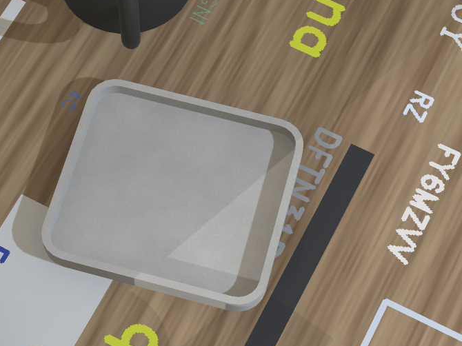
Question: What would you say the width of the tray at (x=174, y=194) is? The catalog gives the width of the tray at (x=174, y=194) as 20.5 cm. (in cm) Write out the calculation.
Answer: True size = 20.5 cm (given)
Answer: 20.5 cm
